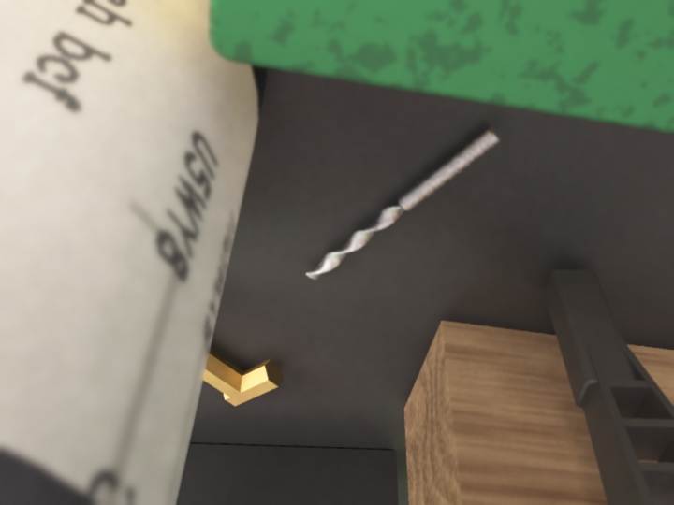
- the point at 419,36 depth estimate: 7.5 centimetres
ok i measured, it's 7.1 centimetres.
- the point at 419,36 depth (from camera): 7.1 centimetres
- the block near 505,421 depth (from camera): 14 centimetres
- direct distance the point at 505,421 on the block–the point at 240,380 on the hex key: 7.1 centimetres
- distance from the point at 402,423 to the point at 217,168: 13.6 centimetres
